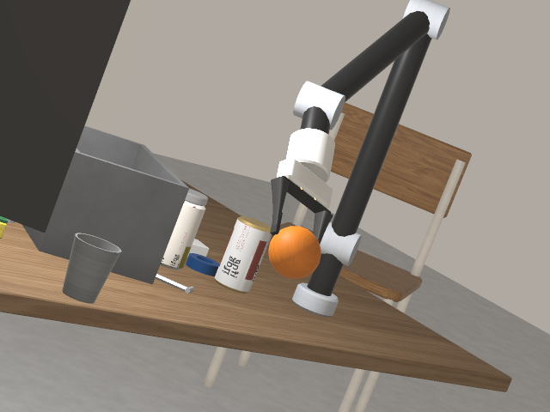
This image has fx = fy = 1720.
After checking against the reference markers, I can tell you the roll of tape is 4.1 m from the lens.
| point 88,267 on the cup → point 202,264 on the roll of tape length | 0.74 m. |
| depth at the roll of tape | 4.1 m. |
